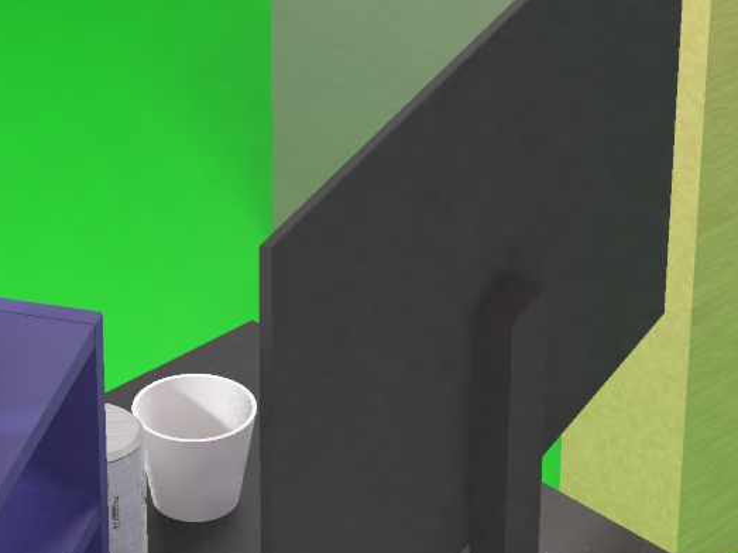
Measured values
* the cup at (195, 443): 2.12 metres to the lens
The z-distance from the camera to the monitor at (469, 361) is 1.94 metres.
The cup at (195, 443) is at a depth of 2.12 metres.
